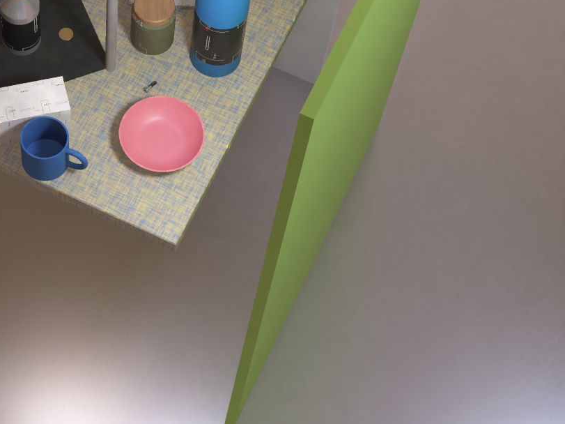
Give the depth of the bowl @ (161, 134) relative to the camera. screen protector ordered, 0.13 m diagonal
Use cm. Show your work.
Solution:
Actual size ≈ 14.0 cm
Endpoints: (119, 134), (204, 134)
Size in the image = 204 - 119 = 85 px
Focal length ≈ 1620 px
Distance from the camera = focal length × actual size / size in the image = 1620 × 14.0 / 85 = 266.8 cm
